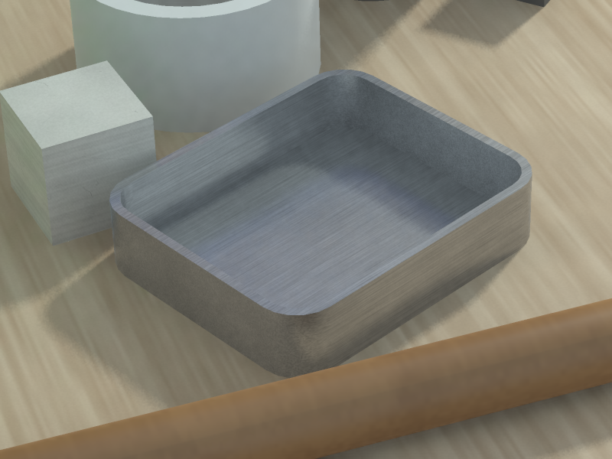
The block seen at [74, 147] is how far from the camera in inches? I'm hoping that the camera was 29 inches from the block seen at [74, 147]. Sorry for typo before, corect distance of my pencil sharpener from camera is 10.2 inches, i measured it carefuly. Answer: 29.9 inches
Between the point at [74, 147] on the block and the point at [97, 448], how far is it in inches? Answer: 5.4 inches
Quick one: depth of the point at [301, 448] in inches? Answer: 26.5 inches
